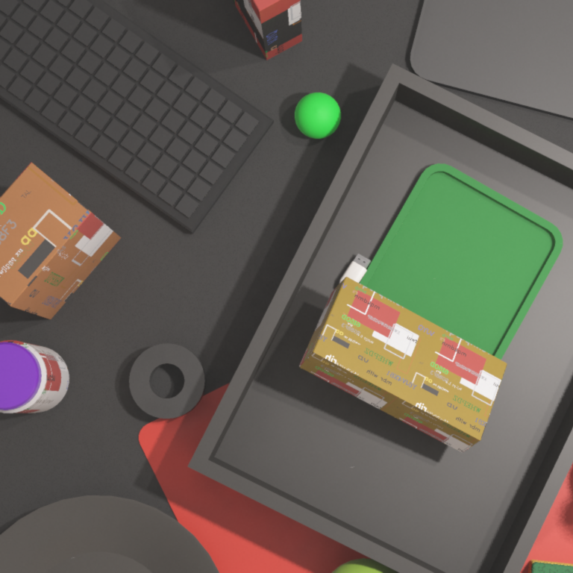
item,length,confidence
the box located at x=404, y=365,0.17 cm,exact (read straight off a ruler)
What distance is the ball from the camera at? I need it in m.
1.28 m.
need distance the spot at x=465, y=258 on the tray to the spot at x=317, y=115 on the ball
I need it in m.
0.19 m.
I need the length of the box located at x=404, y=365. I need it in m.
I think there's been a mix-up: it looks like 0.17 m, not 0.17 cm.
